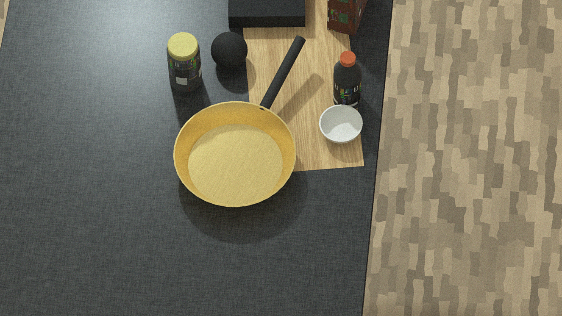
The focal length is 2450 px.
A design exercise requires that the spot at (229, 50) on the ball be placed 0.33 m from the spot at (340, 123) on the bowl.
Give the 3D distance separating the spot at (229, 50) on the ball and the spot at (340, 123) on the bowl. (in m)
0.27 m
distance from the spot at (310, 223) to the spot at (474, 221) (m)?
1.04 m
